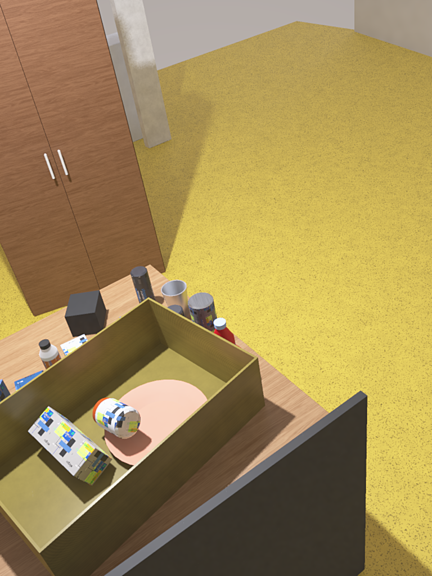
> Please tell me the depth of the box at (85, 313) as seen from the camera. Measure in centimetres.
169 cm
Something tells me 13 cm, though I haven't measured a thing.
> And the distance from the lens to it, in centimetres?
169 cm
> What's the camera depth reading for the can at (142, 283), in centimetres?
174 cm
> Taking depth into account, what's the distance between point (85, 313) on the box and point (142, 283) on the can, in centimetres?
19 cm
